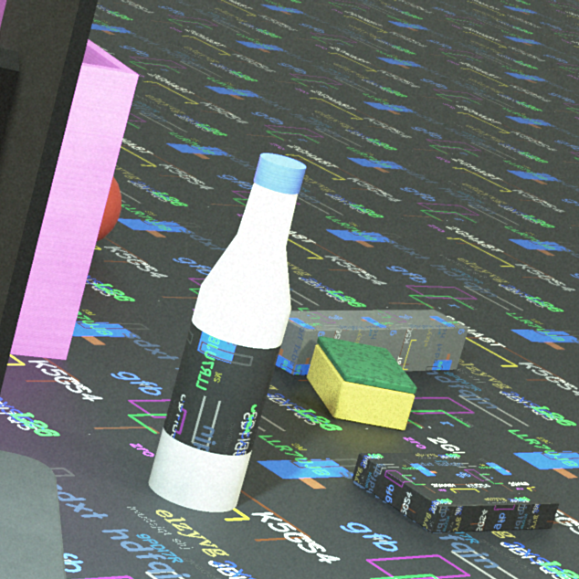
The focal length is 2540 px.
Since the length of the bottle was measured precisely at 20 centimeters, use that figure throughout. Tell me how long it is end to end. 20 centimeters
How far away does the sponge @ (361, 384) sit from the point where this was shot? 162 centimeters
